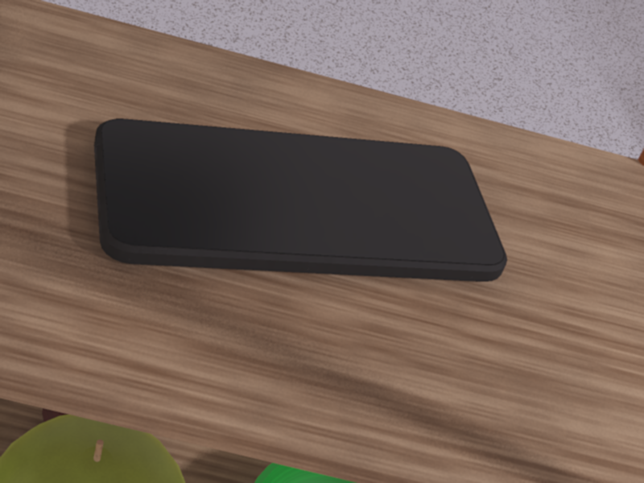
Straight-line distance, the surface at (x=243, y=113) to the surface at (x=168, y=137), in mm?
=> 45 millimetres
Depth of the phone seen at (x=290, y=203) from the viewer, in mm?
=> 405 millimetres
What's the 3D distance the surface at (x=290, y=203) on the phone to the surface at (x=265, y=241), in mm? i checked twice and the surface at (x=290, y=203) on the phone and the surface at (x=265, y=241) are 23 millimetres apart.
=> 23 millimetres
